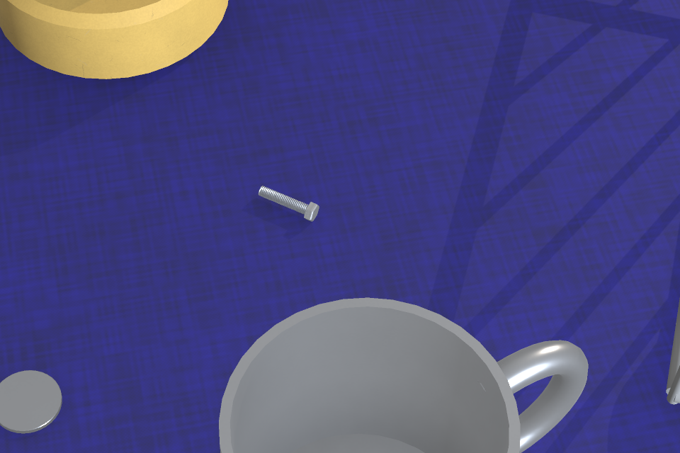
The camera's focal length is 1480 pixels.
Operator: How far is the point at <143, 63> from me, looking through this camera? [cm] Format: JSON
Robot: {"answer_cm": 56}
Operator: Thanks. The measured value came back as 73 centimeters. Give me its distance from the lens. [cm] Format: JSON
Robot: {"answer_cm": 73}
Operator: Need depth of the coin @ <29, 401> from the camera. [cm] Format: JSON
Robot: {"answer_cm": 63}
